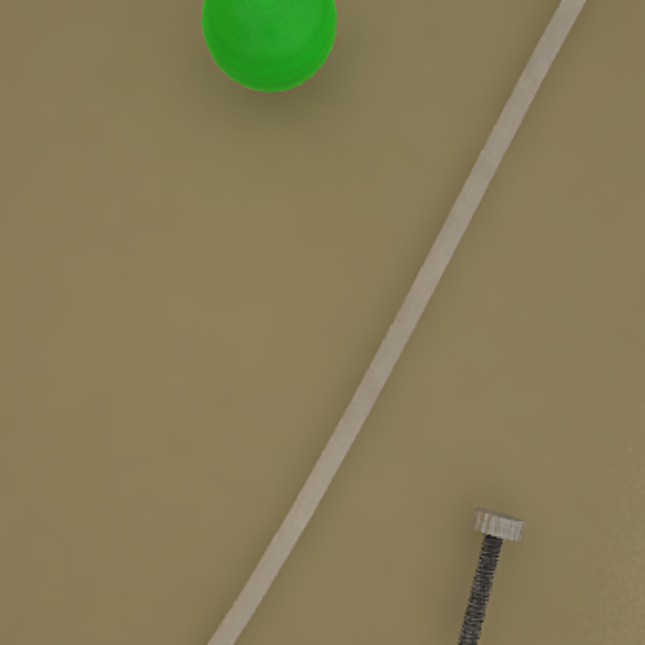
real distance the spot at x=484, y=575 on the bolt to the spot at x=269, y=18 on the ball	0.16 m
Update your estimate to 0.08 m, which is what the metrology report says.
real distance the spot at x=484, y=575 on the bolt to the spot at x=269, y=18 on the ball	0.08 m
